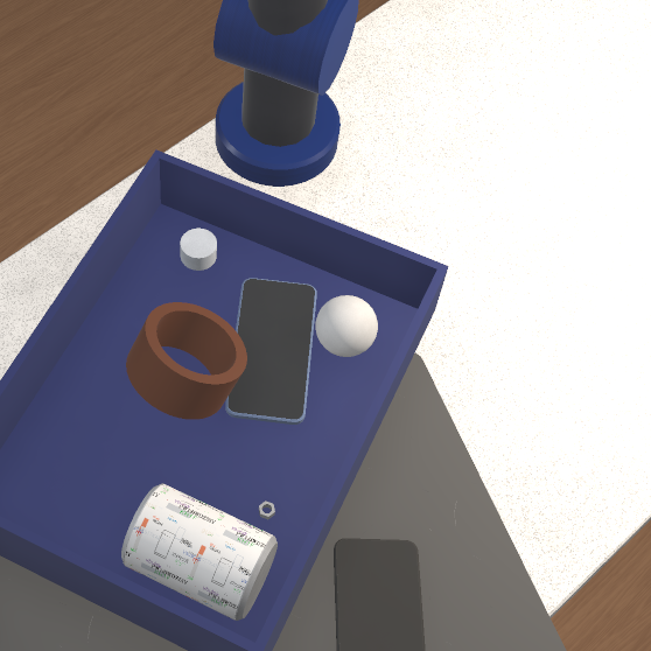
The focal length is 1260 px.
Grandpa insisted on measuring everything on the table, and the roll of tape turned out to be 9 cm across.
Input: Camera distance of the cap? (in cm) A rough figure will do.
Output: Approximately 118 cm.
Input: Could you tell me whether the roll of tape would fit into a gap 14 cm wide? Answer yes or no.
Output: Yes.
